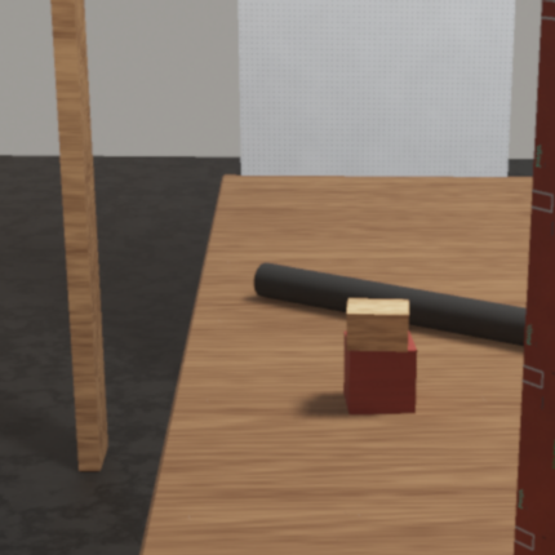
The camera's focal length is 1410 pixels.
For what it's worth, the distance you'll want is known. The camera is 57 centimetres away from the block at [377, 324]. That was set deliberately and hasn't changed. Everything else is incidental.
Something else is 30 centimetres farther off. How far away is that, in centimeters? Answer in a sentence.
That would be 87 centimetres.
